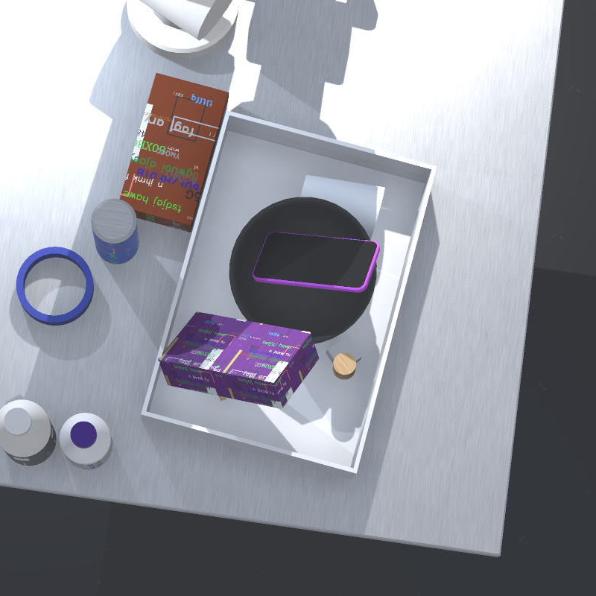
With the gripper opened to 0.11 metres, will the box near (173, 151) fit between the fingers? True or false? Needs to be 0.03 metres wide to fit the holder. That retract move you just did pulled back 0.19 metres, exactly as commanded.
true
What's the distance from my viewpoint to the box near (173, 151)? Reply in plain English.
The z-distance from the camera to the box near (173, 151) is 2.5 metres.
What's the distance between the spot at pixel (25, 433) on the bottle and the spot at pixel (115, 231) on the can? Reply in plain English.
In the real scene, the spot at pixel (25, 433) on the bottle and the spot at pixel (115, 231) on the can are separated by 0.26 metres, point to point.
